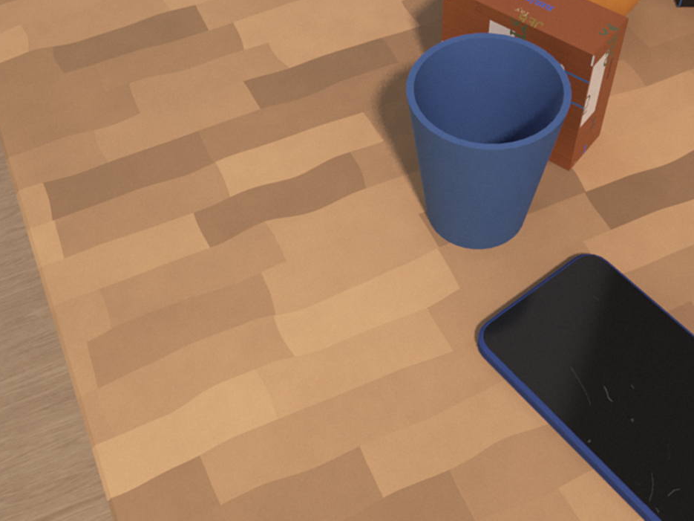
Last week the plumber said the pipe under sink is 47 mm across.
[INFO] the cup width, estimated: 60 mm.
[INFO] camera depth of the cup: 423 mm.
